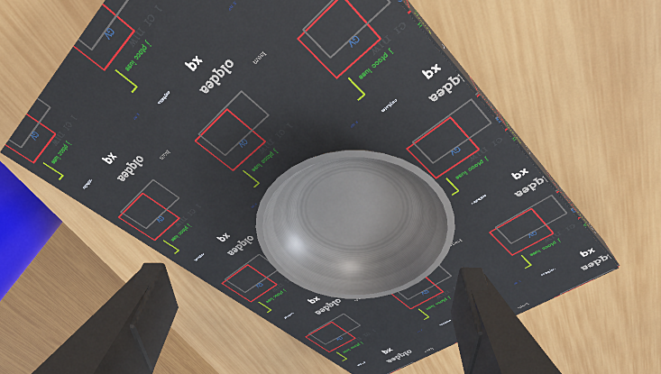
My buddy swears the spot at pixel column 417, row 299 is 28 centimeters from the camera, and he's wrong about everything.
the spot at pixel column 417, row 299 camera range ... 25 centimeters
